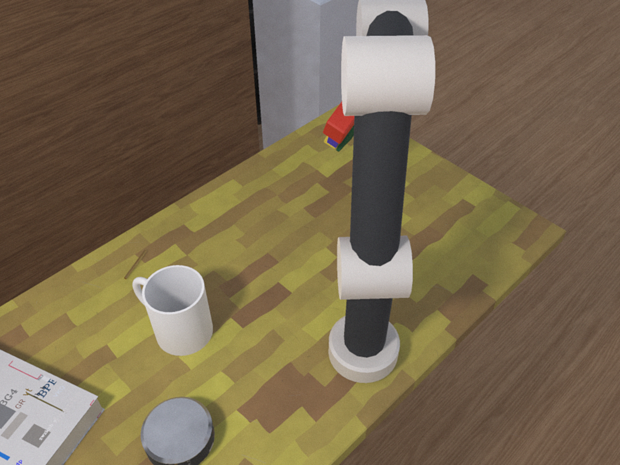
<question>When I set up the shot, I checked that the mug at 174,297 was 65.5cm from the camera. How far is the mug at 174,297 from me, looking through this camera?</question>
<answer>65.5cm</answer>
